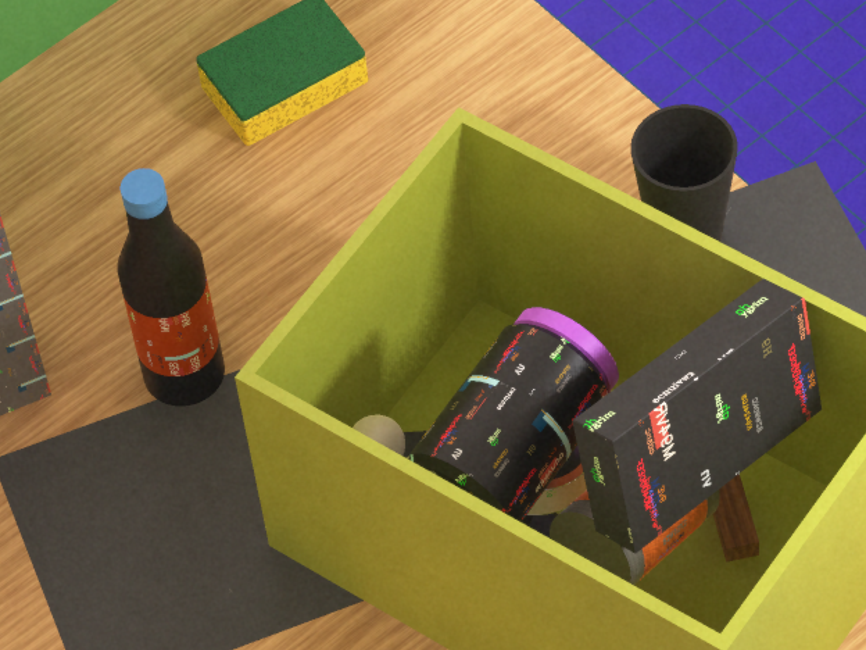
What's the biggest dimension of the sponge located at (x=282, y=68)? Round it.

I'd say 12 centimetres.

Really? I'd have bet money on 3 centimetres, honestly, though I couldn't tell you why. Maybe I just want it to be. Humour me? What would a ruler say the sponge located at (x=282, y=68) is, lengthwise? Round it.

Probably 12 centimetres.

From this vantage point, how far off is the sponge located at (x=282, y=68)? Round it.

The depth is 280 centimetres.

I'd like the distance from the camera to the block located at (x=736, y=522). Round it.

Somewhere near 258 centimetres.

